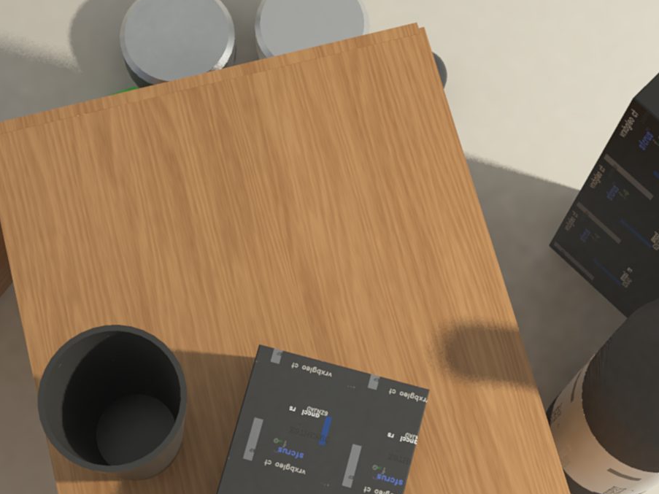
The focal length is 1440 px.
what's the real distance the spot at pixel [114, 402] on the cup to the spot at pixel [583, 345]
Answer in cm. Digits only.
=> 39
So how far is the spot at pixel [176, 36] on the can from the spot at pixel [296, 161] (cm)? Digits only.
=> 26.9
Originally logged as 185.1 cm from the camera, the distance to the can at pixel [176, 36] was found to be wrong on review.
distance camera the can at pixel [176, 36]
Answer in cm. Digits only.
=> 105.7
